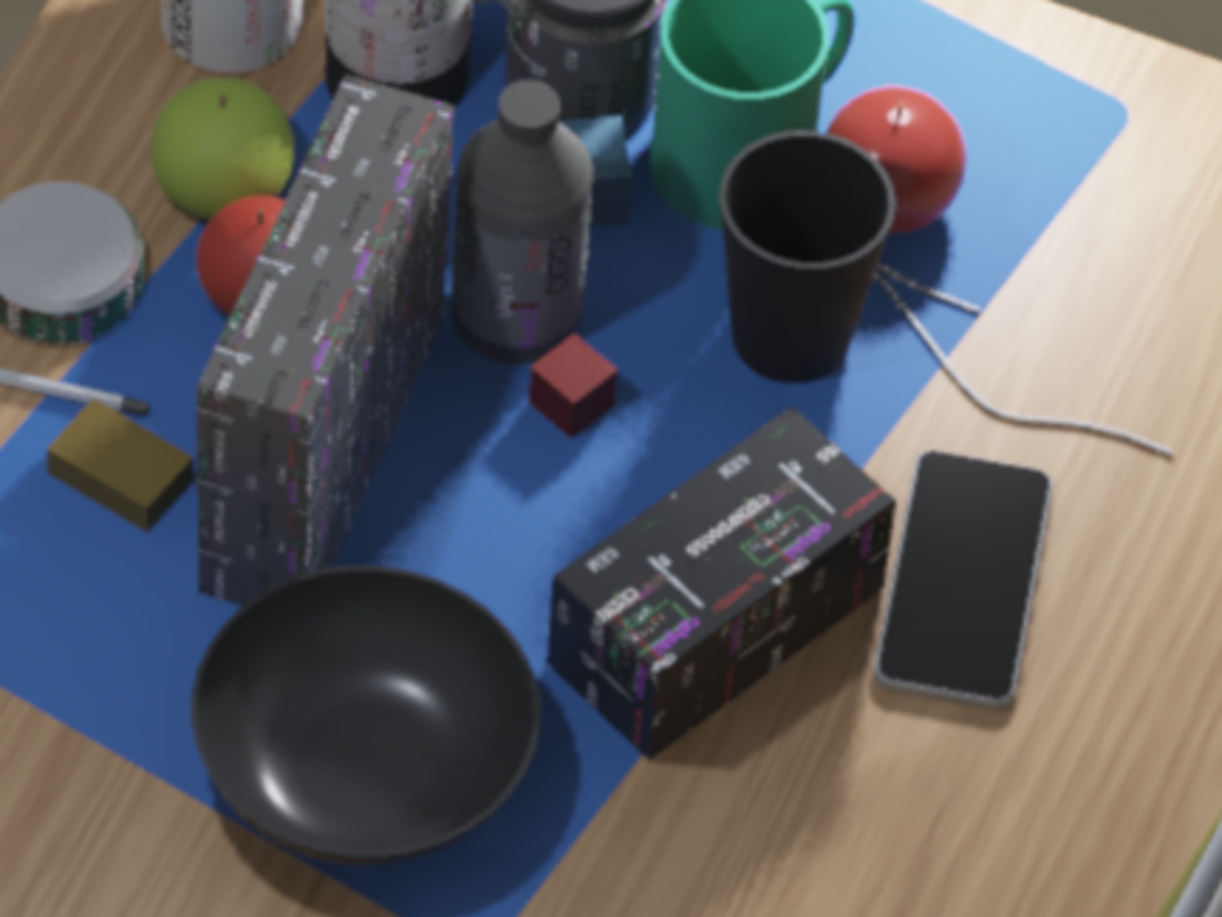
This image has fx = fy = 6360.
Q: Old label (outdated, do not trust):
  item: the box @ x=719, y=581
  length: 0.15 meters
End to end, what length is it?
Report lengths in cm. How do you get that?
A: Depth ~ 310.5 cm
Edge pixels: (575, 687), (867, 473)
Span in pixels = sqrt((867 - 575)**2 + (687 - 473)**2) = 362 px
Physical span = depth * span in pixels / focal length = 310.5 * 362 / 6360 = 17.7 cm
